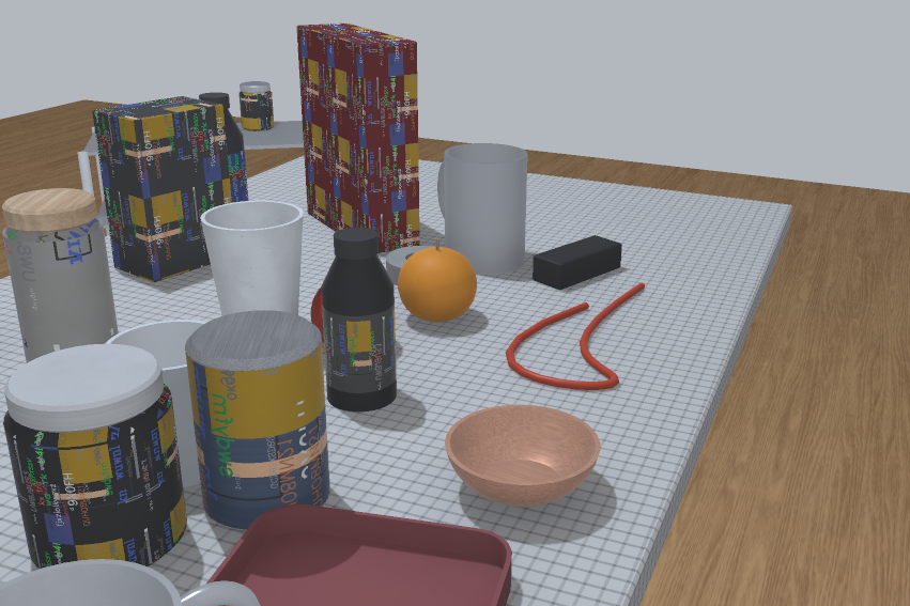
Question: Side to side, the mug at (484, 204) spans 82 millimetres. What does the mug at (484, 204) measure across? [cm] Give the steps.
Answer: Physical size = 8.2 cm (given)
There's nothing to calculate: the width is 8.2 cm.
